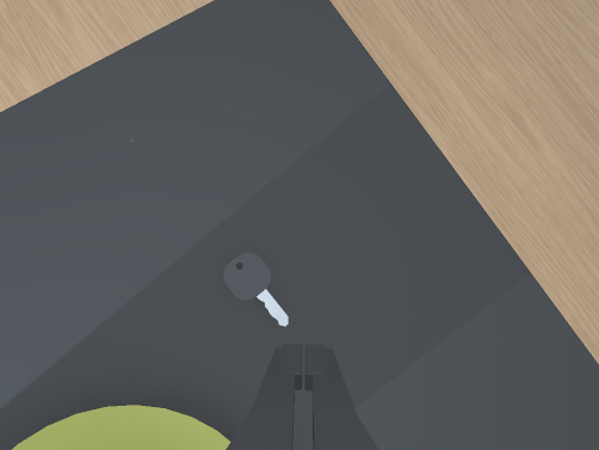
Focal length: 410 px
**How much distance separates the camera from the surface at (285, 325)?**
around 22.5 cm

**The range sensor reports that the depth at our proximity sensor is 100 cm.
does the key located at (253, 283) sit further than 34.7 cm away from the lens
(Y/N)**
N

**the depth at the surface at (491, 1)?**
around 140.3 cm

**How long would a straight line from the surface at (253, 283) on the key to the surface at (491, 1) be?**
around 158.4 cm

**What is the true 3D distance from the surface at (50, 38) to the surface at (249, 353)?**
around 137.6 cm

